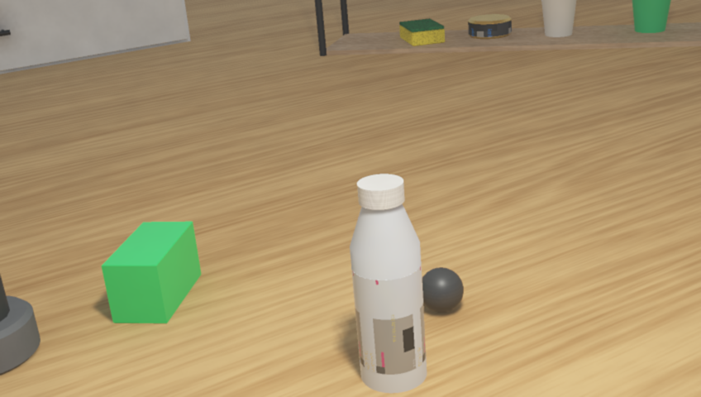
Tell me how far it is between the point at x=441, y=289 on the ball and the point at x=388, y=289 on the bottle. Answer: 11.6 cm
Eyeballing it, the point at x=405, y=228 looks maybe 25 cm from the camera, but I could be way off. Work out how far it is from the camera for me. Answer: 53 cm
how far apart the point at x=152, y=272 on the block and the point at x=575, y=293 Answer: 34.3 cm
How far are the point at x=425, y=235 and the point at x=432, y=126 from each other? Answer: 36.2 cm
